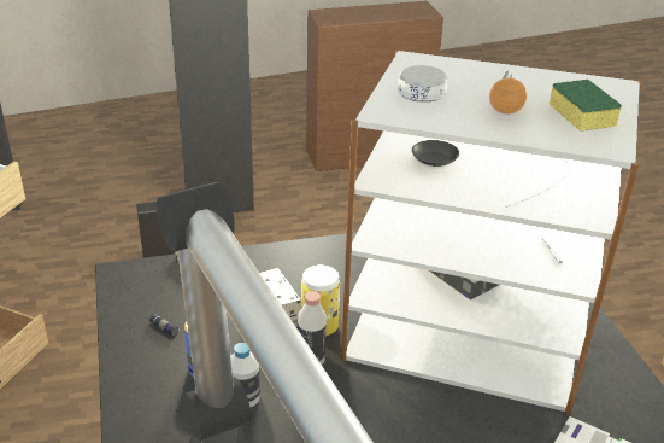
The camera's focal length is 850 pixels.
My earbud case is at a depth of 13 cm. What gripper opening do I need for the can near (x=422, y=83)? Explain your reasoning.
Depth: about 146.8 cm
Endpoints: (399, 81), (446, 86)
Span in the image = sqrt((446 - 399)^2 + (86 - 81)^2) = 47 px
Real span = depth * span in the image / focal length = 146.8 * 47 / 850 = 8.1 cm
